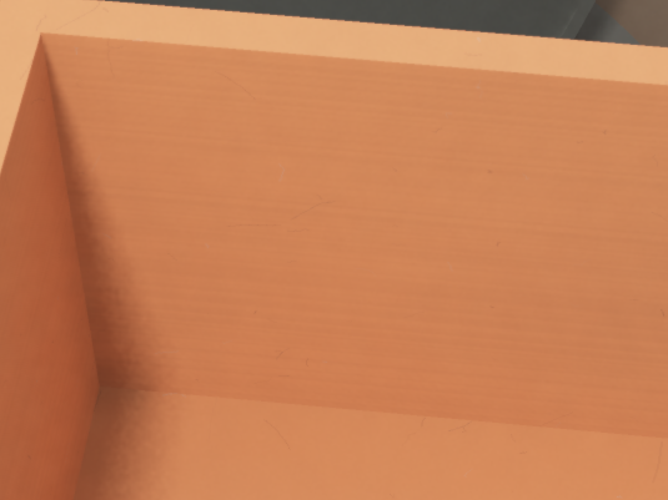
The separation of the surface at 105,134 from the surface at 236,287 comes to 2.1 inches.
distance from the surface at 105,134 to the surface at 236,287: 2.1 inches.
